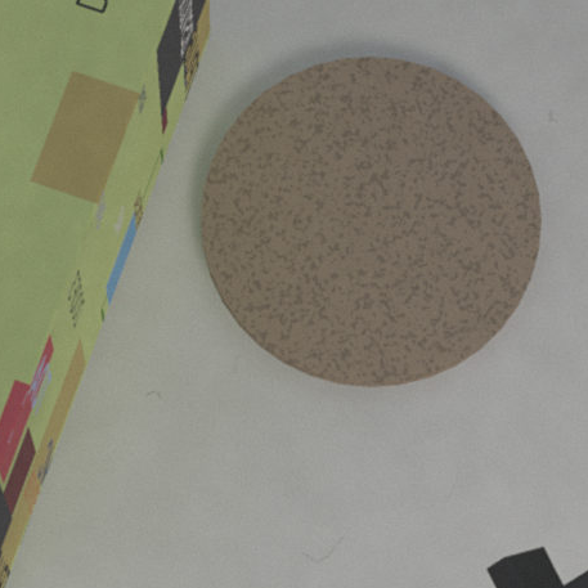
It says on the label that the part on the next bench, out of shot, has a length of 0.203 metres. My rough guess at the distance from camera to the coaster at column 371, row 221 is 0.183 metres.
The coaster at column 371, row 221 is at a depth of 0.832 metres.
